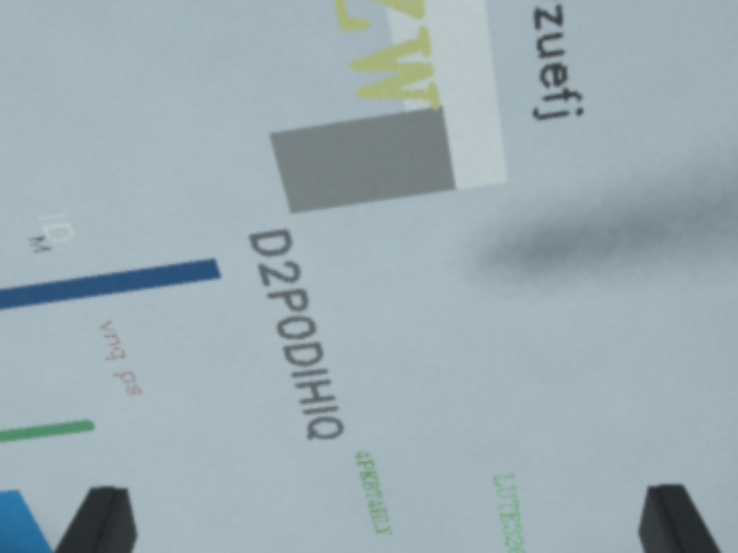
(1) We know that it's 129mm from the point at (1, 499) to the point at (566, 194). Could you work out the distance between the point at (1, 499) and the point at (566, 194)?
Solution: 129mm
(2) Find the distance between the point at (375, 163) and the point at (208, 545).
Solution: about 95mm
